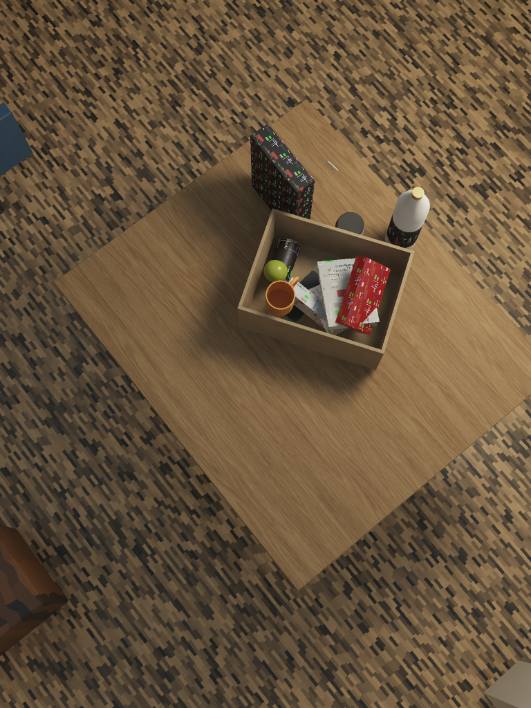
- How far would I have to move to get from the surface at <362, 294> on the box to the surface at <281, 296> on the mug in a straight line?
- Approx. 0.7 ft.
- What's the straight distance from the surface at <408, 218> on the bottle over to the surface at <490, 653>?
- Approx. 5.3 ft.
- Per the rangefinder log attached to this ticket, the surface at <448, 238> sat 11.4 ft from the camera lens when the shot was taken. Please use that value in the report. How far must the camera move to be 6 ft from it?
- 5.4 ft.
